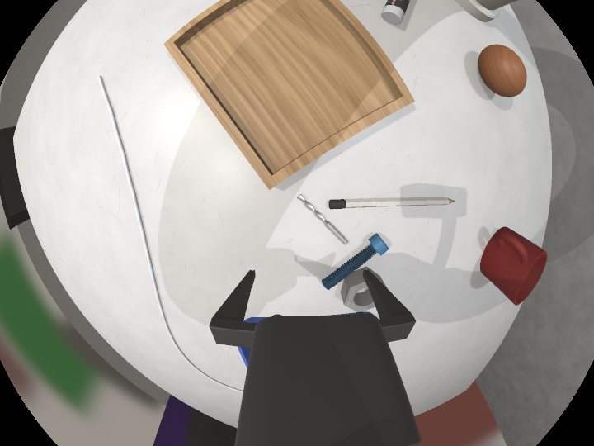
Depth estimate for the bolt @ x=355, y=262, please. ~0.17 m.
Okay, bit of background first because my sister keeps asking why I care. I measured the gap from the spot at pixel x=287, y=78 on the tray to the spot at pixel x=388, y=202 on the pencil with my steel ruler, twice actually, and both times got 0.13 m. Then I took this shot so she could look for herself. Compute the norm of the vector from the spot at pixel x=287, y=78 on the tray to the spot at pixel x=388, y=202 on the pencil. 0.13 m.
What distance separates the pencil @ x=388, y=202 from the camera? ~0.161 m.
